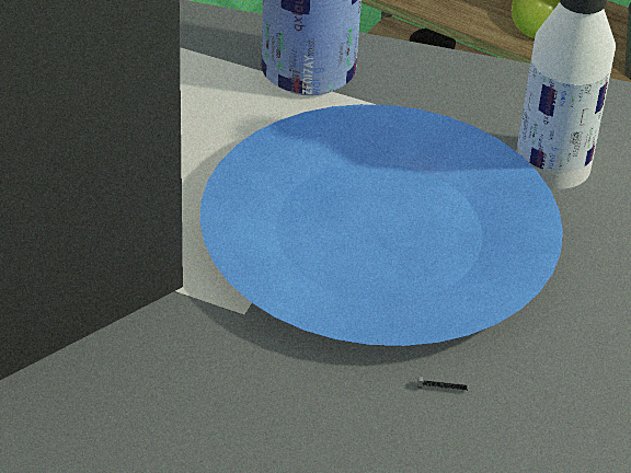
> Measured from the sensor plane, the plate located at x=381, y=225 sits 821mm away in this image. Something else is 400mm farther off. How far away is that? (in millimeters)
That would be 1221mm.
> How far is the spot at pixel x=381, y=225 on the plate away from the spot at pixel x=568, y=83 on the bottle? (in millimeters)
It comes to 112mm.
